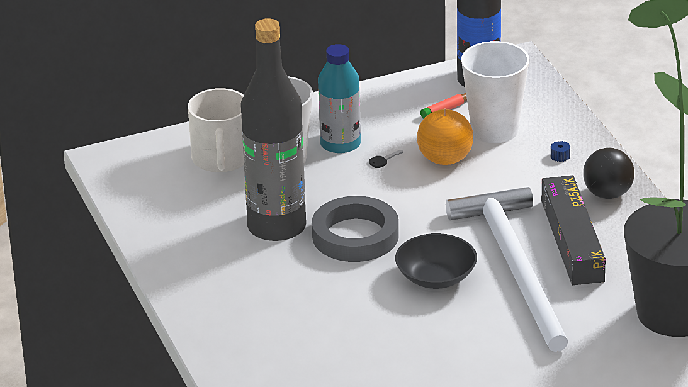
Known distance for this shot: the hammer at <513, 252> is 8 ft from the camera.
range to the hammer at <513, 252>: 8 ft
